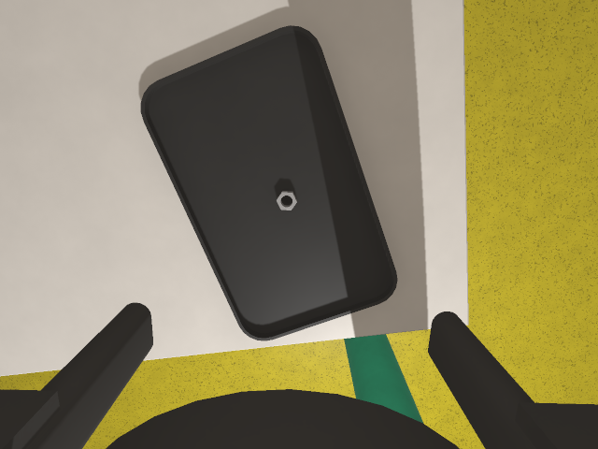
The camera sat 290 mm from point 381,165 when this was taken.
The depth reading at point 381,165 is 290 mm.
